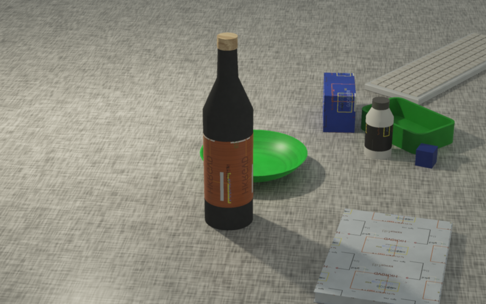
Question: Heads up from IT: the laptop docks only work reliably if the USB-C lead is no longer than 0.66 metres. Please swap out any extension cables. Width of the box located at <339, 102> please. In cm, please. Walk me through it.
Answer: Distance ≈ 185.5 cm
Endpoints: (322, 102), (355, 103)
Span in the image = √((355 − 322)² + (103 − 102)²) = 33 px
Focal length ≈ 1010 px
Real span = distance × span in the image / focal length = 185.5 × 33 / 1010 = 6.1 cm
